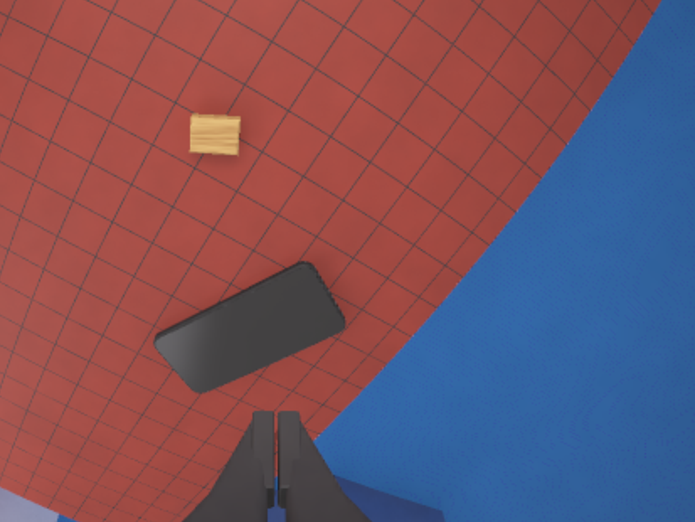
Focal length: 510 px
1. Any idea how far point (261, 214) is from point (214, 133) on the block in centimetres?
I'd say 7.2 centimeters.
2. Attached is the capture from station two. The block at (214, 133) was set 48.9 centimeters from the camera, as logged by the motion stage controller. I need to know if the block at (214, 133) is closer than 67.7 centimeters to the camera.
Yes
